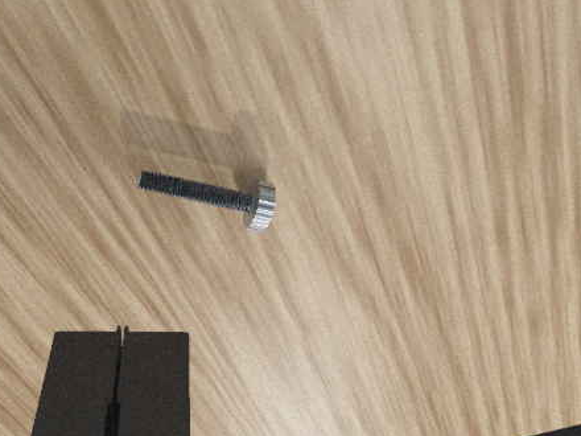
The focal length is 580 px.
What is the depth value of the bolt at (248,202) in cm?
16.4 cm

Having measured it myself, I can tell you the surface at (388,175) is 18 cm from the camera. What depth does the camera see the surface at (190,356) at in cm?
21.5 cm

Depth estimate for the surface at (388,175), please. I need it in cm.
18 cm

